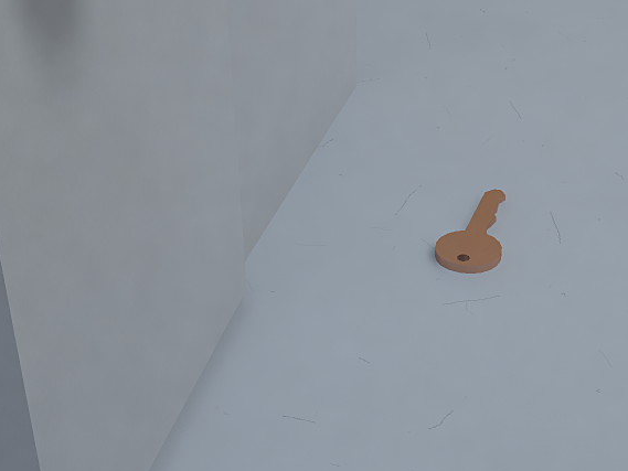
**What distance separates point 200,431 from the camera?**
about 316mm

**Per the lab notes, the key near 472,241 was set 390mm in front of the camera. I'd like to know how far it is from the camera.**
390mm

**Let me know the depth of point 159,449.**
about 309mm

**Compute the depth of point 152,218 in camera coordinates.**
about 287mm

